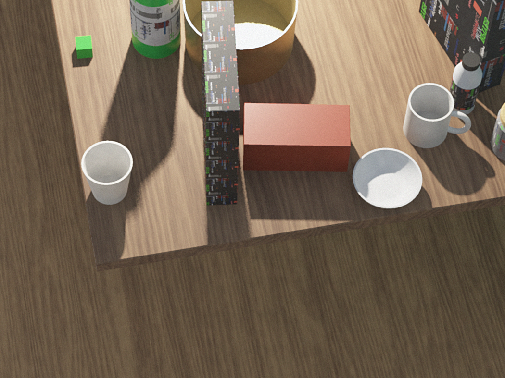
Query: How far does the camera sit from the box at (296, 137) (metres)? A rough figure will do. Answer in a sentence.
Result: In camera coordinates, the box at (296, 137) has a depth of 2.8 meters.
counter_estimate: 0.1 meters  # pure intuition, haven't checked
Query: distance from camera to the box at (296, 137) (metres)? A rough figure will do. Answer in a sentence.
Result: In camera coordinates, the box at (296, 137) has a depth of 2.8 meters.
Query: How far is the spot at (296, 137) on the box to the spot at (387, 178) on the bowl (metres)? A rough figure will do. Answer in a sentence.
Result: The direct distance between the spot at (296, 137) on the box and the spot at (387, 178) on the bowl works out to 0.2 meters.
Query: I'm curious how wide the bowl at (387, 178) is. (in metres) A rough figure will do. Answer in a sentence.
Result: In reality, the bowl at (387, 178) is 0.1 meters wide.
